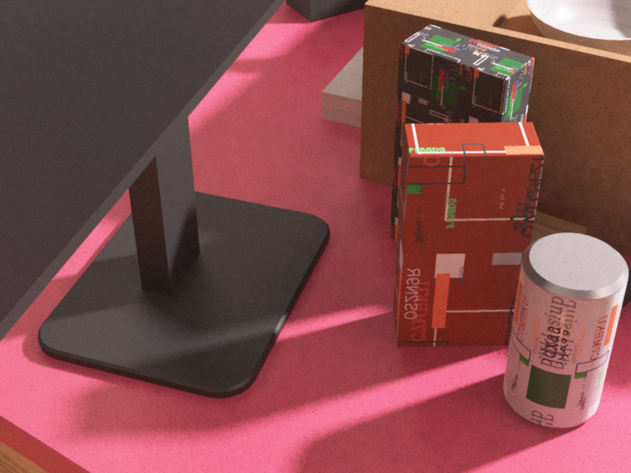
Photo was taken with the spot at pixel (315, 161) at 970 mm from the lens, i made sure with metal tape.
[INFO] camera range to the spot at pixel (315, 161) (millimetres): 970
